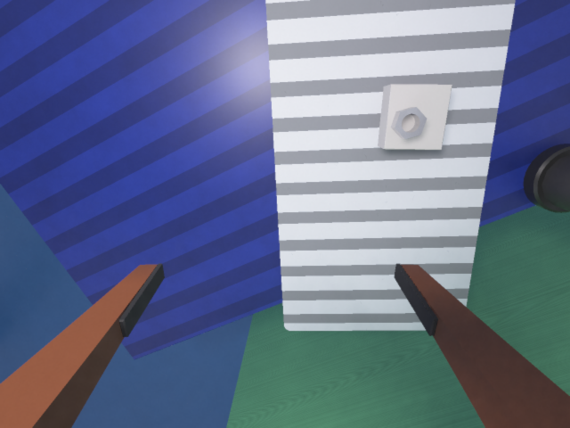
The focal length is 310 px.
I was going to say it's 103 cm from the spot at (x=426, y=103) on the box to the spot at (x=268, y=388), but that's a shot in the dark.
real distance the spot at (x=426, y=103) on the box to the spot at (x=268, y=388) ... 74.9 cm
